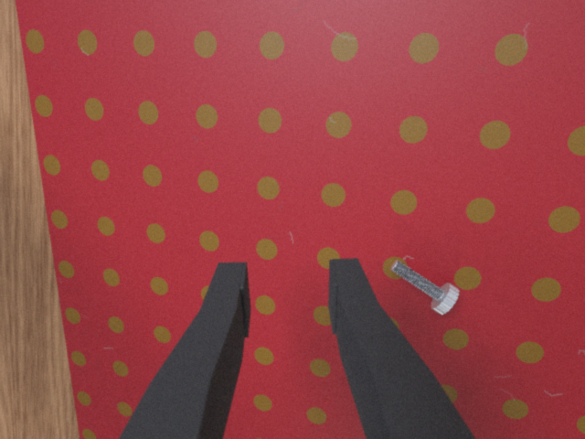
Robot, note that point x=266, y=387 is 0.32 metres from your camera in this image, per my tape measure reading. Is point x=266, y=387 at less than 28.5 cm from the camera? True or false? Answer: false
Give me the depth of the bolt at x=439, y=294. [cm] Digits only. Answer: 24.9
